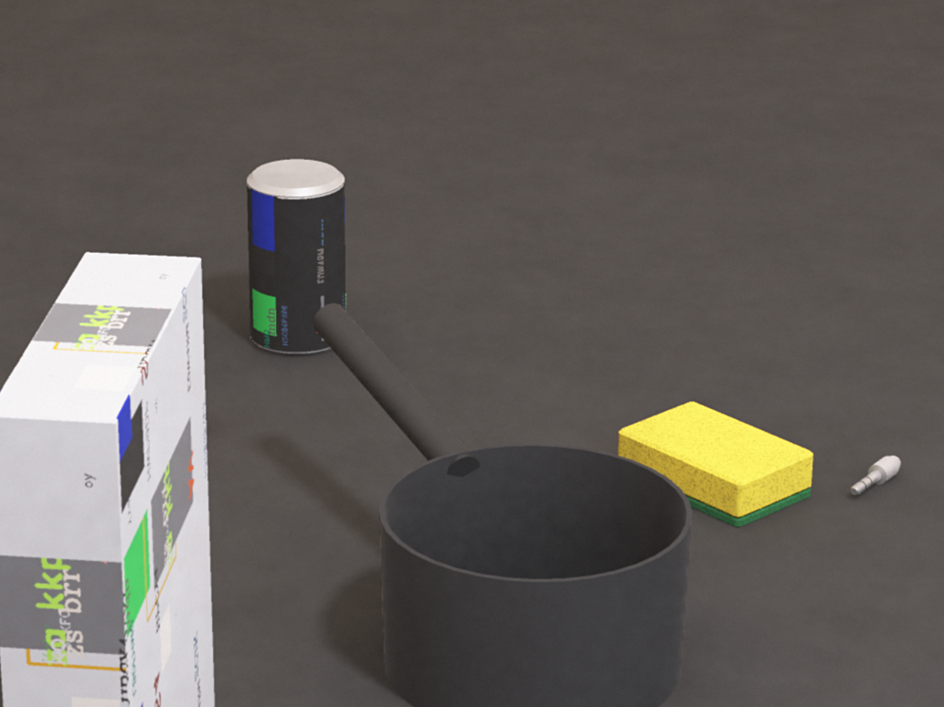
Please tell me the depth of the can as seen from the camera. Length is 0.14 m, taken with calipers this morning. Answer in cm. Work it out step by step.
Physical size ≈ 14.0 cm (given)
Endpoints: (295, 160), (299, 355)
Size in the image = sqrt((299 - 295)^2 + (355 - 160)^2) = 195 px
Focal length ≈ 3070 px
Depth = focal length * physical size / size in the image = 3070 * 14.0 / 195 = 220.4 cm
